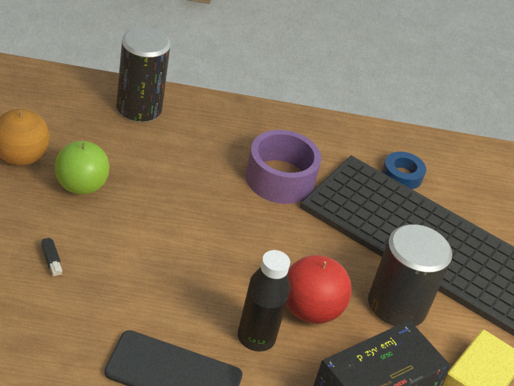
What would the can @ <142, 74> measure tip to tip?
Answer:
13 centimetres
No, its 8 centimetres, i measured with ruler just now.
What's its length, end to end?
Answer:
8 centimetres
